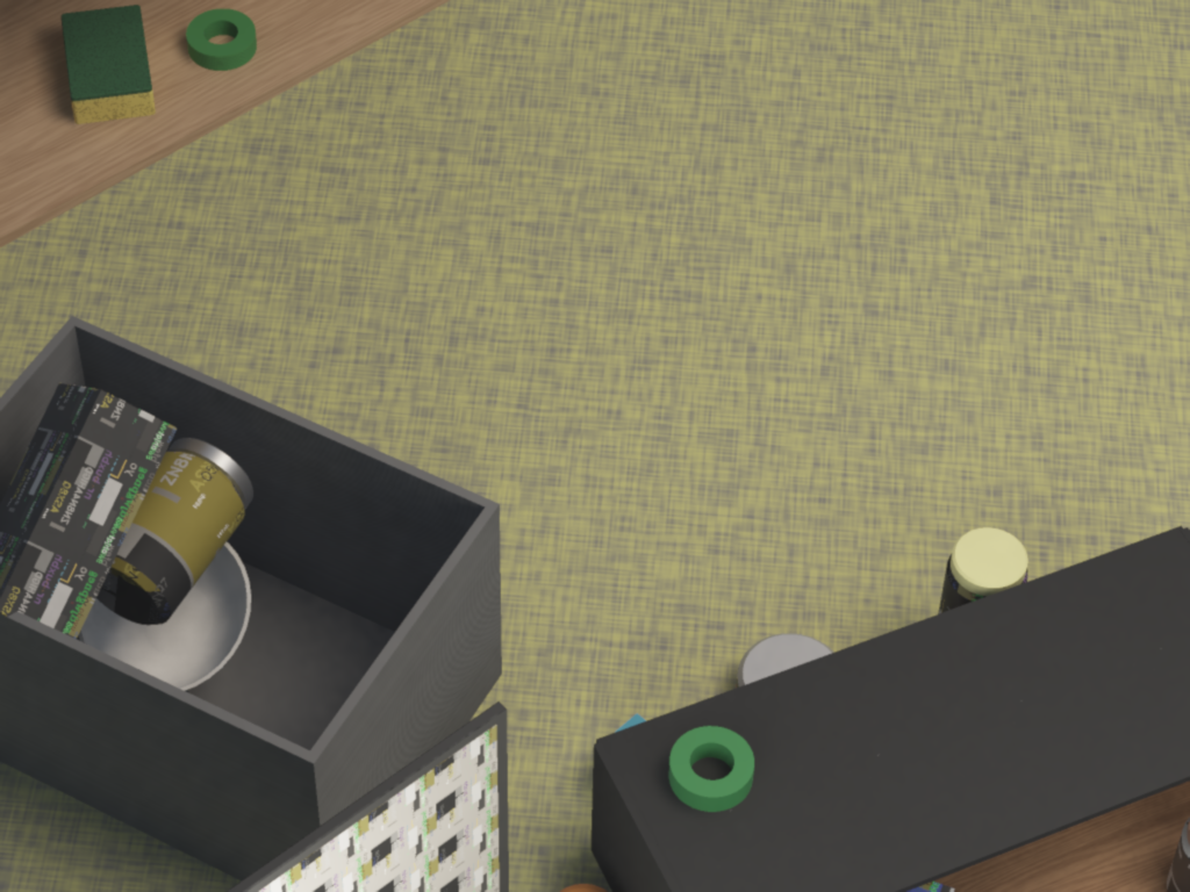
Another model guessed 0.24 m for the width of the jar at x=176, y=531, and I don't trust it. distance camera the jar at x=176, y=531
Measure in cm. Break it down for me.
Actual span ≈ 7.0 cm
Edges: (135, 515), (217, 554)
Span in pixels = √((217 − 135)² + (554 − 515)²) = 91 px
Focal length ≈ 3030 px
Distance from the camera = focal length × actual span / span in pixels = 3030 × 7.0 / 91 = 233.1 cm
